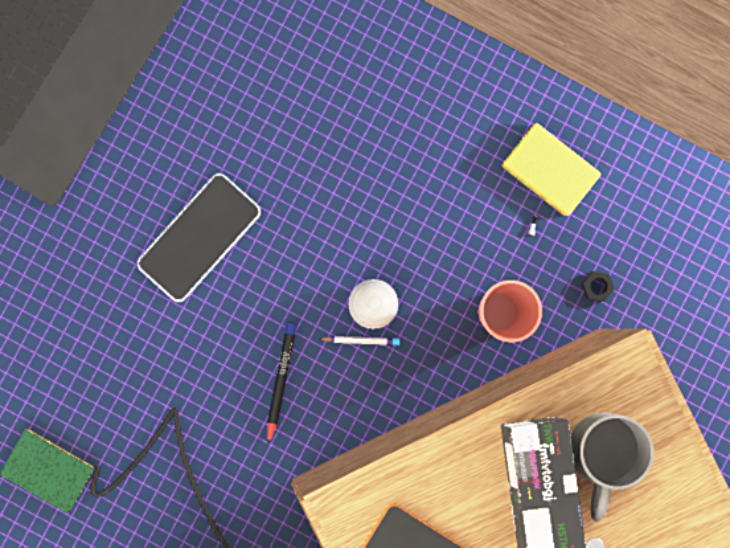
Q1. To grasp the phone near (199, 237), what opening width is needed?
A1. about 0.07 m

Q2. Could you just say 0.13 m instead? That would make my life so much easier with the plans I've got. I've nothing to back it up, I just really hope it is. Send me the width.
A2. about 0.07 m

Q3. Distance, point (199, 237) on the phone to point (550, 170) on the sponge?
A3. about 0.41 m

